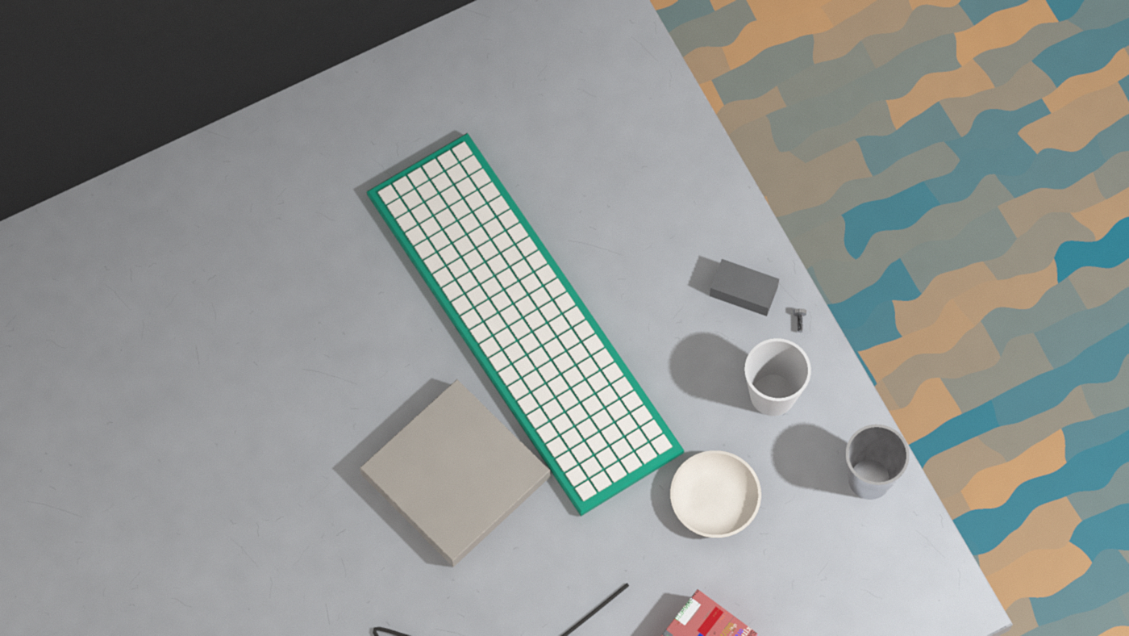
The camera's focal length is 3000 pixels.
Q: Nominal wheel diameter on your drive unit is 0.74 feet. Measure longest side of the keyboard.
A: About 1.4 feet
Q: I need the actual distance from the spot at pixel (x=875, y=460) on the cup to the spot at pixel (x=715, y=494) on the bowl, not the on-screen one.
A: About 0.6 feet
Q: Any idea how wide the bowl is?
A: About 0.3 feet
